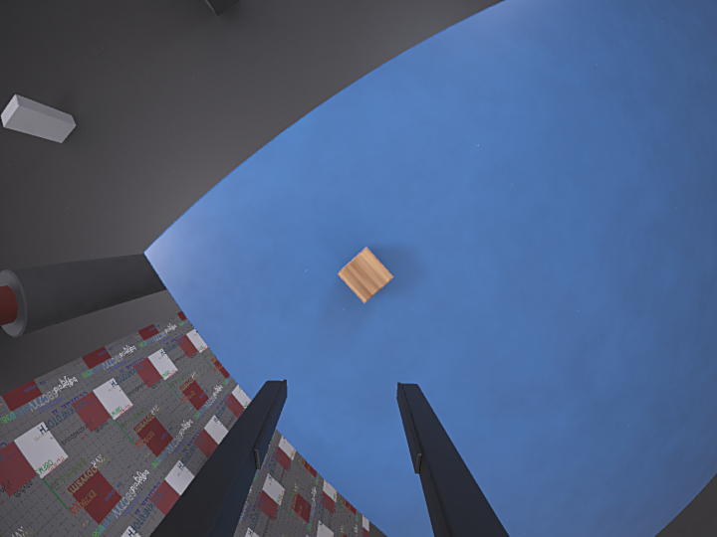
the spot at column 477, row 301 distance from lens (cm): 33.1
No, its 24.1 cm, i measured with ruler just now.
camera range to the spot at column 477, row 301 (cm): 24.1
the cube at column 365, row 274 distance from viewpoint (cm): 21.5
